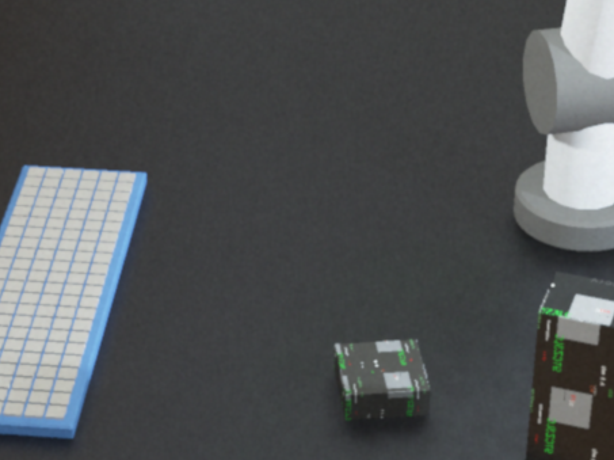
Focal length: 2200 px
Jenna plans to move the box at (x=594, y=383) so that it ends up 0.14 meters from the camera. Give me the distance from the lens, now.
Approximately 1.83 meters.
